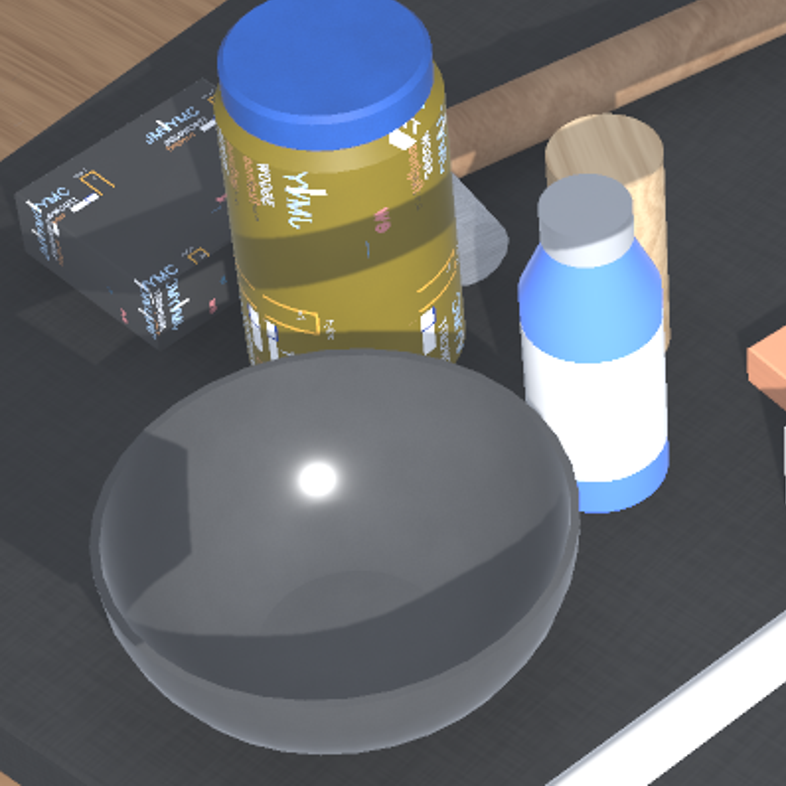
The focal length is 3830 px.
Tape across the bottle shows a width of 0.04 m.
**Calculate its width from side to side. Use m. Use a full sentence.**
The physical width of the bottle comes out to 0.04 m.

